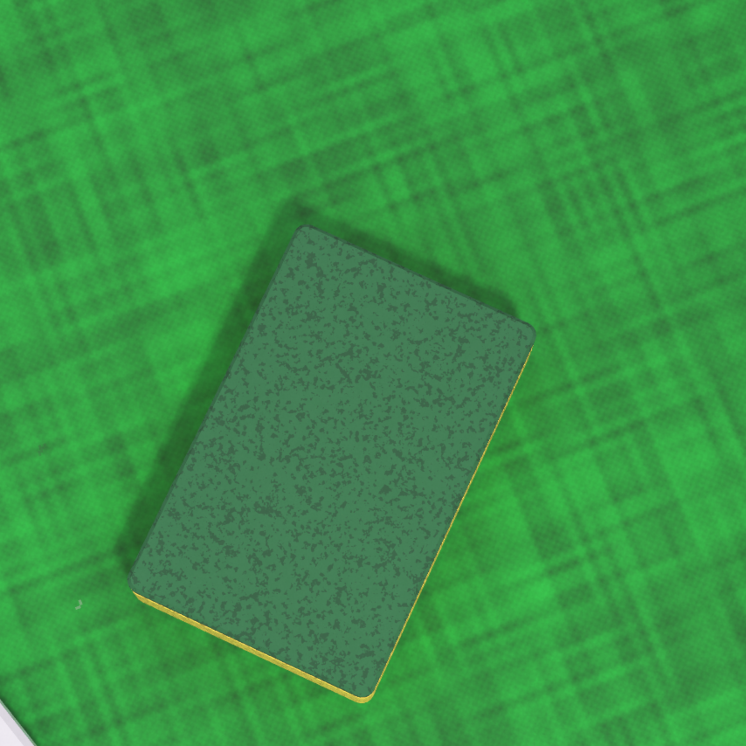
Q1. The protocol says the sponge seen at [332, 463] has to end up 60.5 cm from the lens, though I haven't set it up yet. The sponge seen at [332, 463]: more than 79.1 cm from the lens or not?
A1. No

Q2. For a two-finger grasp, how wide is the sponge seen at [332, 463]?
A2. 7.1 cm

